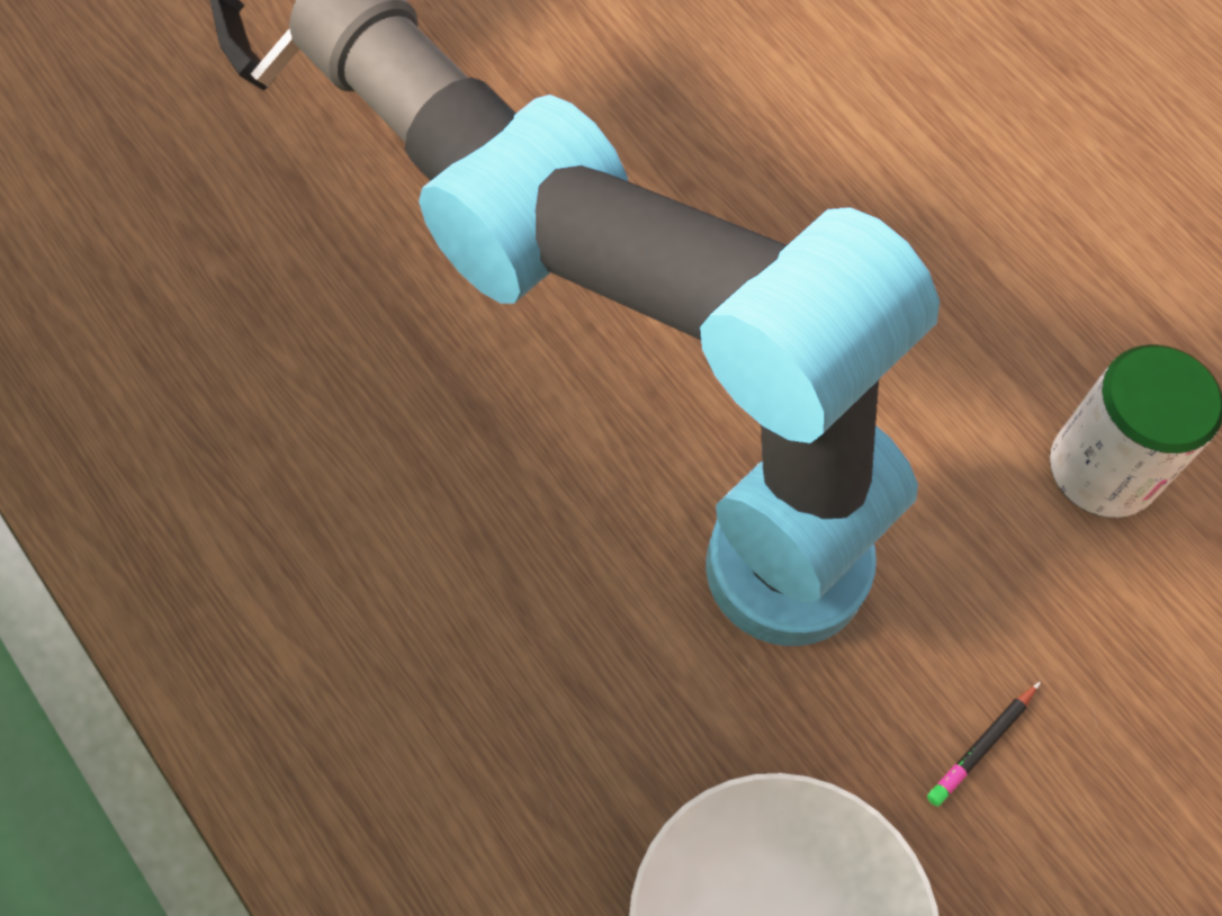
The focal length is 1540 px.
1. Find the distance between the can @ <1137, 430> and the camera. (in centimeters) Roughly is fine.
92 cm
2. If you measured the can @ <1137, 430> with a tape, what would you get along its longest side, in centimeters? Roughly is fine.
12 cm
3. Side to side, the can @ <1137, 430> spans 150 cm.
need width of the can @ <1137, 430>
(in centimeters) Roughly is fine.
That 150 cm doesn't fit this picture. I'd estimate 7 cm.
